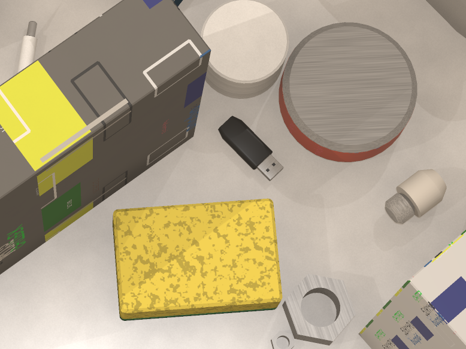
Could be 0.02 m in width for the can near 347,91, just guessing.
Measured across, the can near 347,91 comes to 0.08 m.
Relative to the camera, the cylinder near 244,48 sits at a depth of 1.25 m.
